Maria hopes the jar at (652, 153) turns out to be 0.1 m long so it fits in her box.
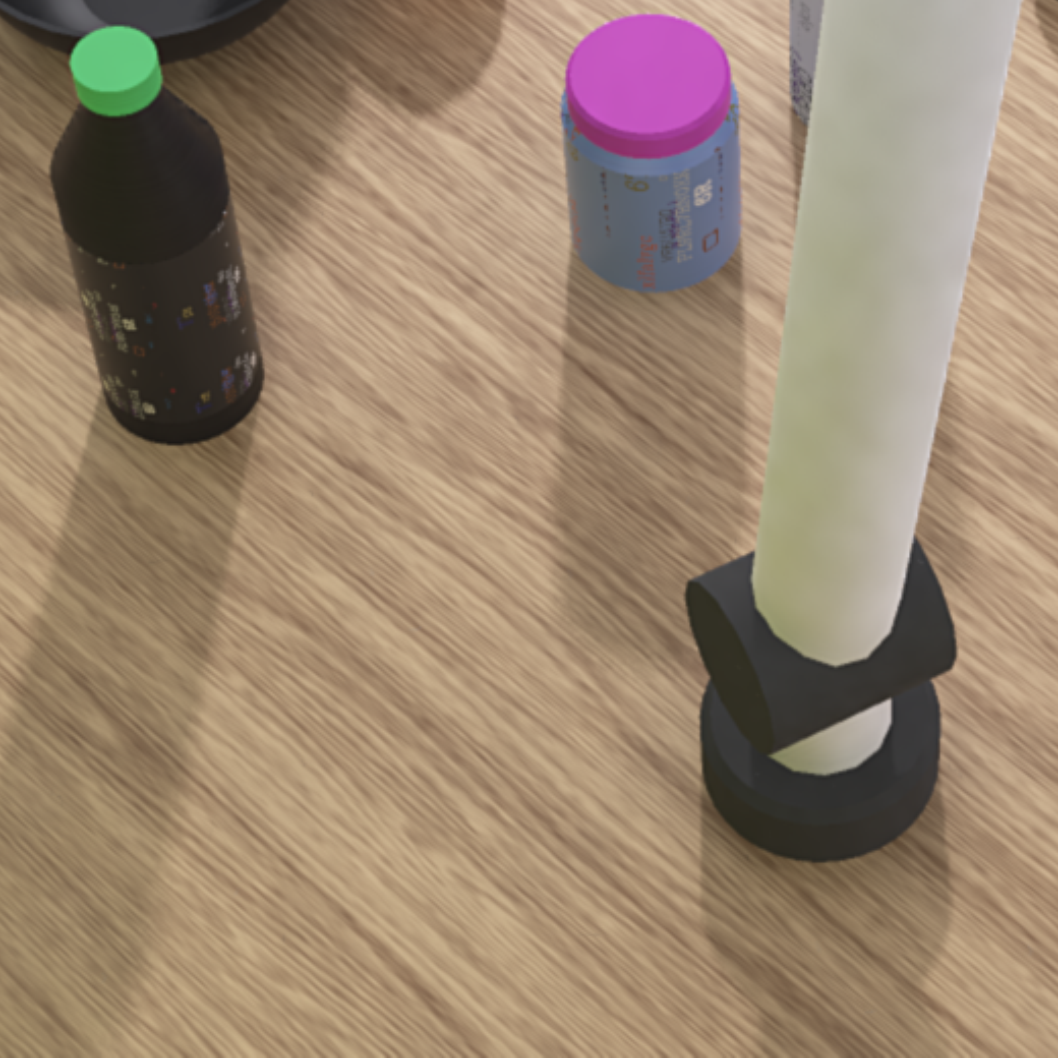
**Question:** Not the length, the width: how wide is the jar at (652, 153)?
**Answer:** About 0.07 m.

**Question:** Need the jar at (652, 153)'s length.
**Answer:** That's around 0.11 m.

